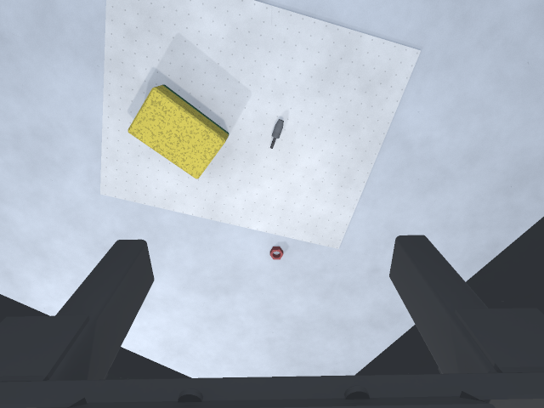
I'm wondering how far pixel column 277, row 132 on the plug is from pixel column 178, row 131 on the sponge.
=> About 0.107 metres apart.
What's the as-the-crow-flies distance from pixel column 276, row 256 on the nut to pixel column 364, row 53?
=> That's roughly 0.268 metres.
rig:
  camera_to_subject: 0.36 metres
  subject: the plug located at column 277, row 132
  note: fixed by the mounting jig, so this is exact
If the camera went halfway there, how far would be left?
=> That comes to 0.18 metres.
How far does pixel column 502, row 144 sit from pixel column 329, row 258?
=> 0.249 metres
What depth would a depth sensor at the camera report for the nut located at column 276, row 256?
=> That's 0.44 metres.
